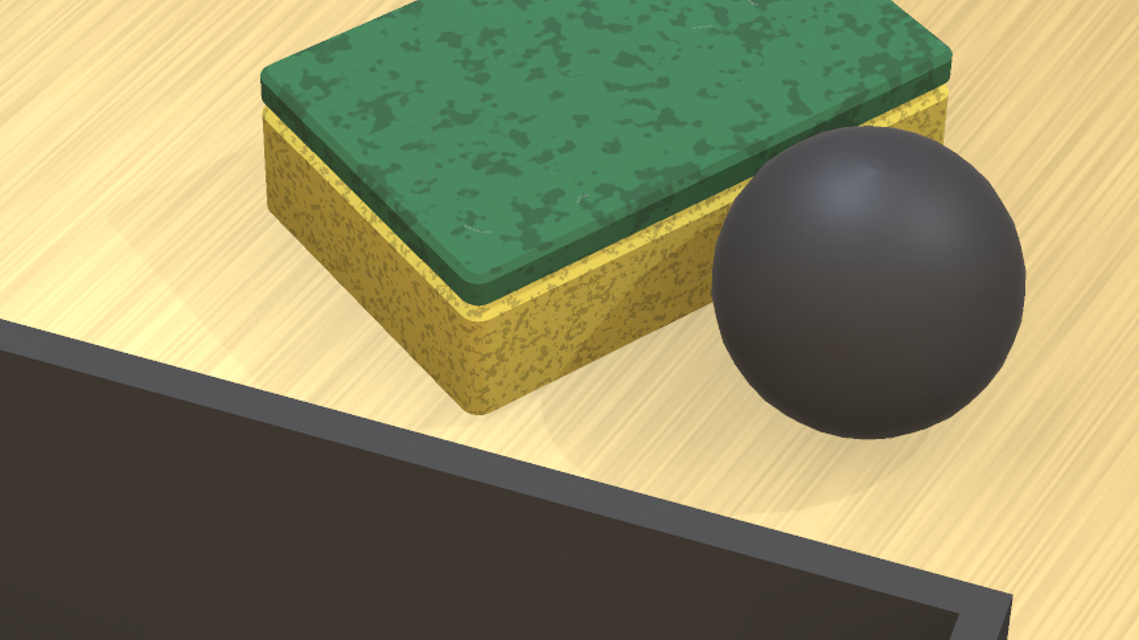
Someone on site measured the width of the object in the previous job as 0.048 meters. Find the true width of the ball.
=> The ball: about 0.042 meters.
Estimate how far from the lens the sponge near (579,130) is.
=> Close to 0.531 meters.
